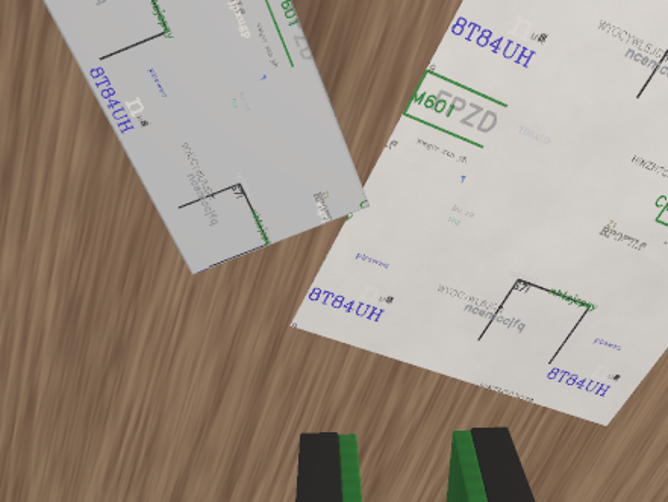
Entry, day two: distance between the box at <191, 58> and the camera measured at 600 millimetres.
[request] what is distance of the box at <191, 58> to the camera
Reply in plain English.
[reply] The depth is 600 millimetres.
